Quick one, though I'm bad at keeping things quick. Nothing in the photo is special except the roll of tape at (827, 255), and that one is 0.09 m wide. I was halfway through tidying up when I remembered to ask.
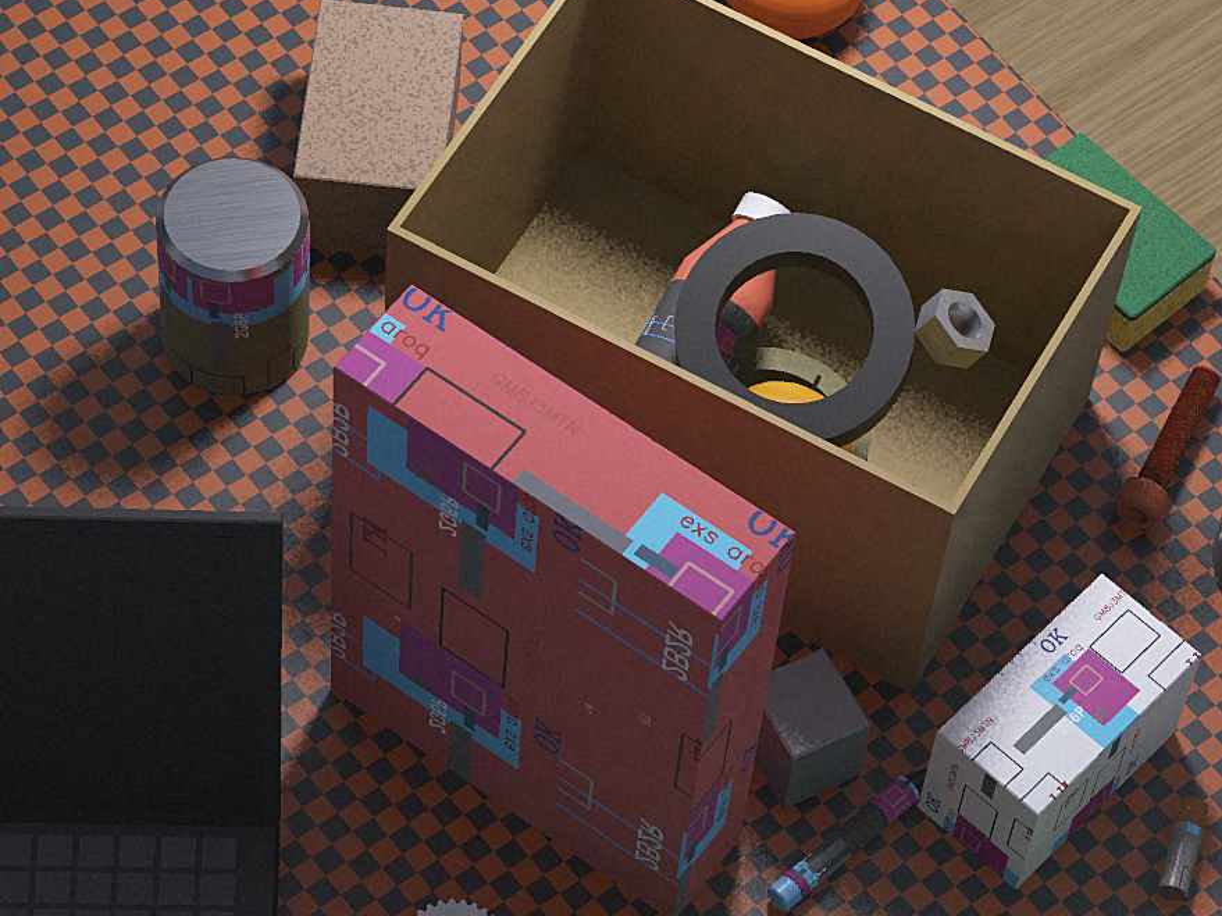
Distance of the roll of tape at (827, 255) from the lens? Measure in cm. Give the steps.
Physical span = 9.0 cm (as stated)
Opposite edges: (697, 262), (908, 369)
Apparent span = sqrt((908 - 697)**2 + (369 - 262)**2) = 237 px
Focal length ~ 4340 px
Distance from the camera = focal length * physical span / apparent span = 4340 * 9.0 / 237 = 164.8 cm
